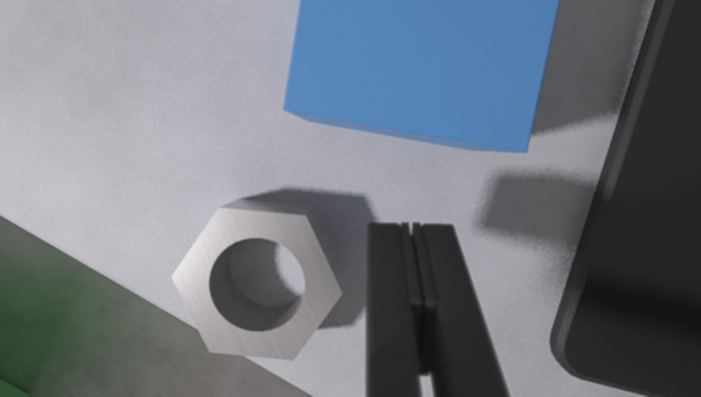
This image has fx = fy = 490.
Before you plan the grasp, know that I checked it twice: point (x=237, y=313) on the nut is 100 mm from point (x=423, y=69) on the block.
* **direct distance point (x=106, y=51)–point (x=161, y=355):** 1141 mm
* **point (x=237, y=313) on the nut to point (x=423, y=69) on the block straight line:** 100 mm
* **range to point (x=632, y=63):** 164 mm
